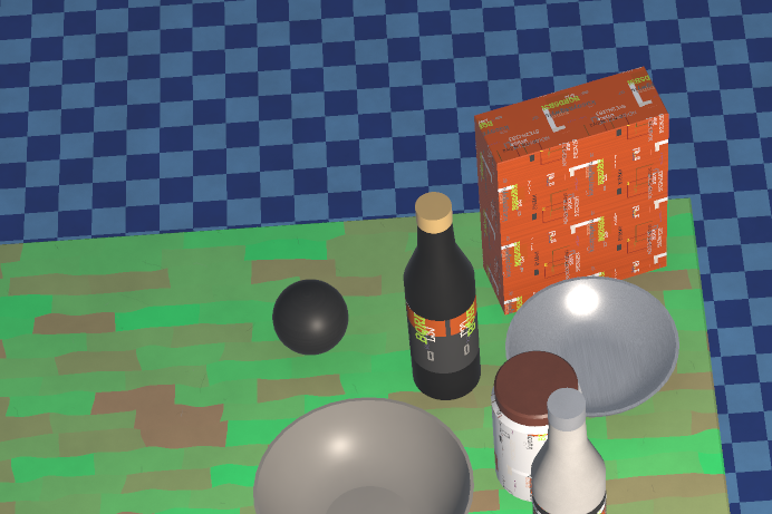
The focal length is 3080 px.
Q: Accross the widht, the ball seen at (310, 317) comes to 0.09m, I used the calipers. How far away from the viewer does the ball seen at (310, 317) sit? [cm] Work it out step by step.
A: Real size ≈ 9.0 cm (as stated)
Opposite edges: (276, 334), (344, 300)
Size in the image = √((344 − 276)² + (334 − 300)²) = 76 px
Distance from the camera = focal length × real size / size in the image = 3080 × 9.0 / 76 = 364.7 cm
